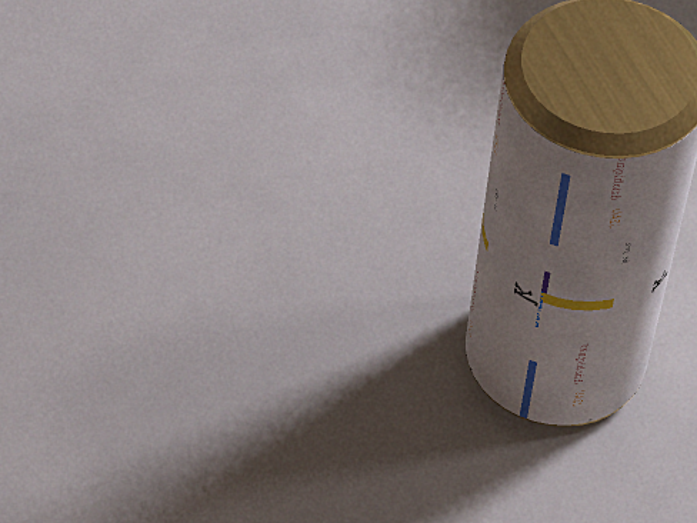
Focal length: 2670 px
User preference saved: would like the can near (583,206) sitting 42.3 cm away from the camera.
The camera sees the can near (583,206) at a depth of 68.9 cm.
